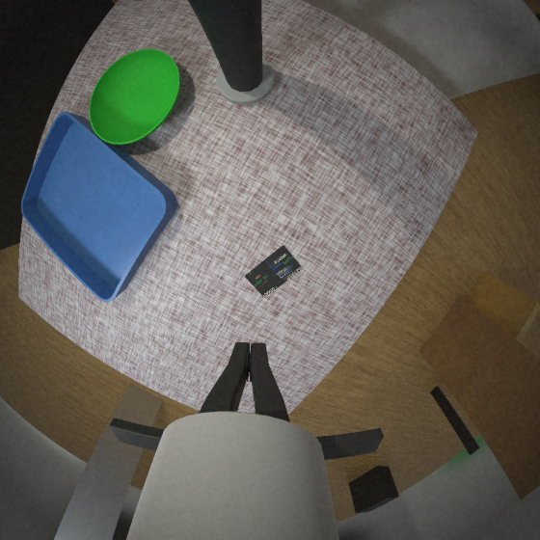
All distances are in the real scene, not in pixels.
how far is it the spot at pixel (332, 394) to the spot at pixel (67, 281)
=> roughly 62.9 inches
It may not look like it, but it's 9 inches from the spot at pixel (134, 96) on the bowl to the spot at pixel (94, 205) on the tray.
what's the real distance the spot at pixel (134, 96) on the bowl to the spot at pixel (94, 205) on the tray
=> 9 inches
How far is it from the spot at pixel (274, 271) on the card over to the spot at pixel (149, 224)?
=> roughly 9.8 inches
